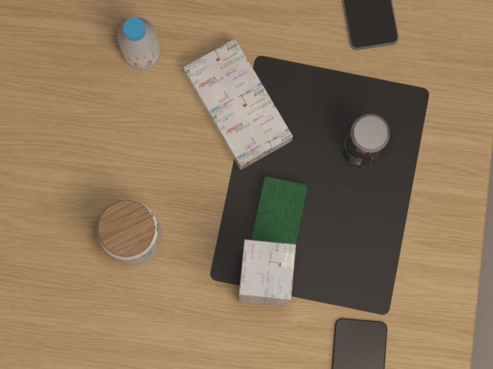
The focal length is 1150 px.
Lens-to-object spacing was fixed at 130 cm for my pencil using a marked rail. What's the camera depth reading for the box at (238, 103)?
approx. 166 cm

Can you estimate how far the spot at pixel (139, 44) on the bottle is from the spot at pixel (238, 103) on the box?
approx. 17 cm

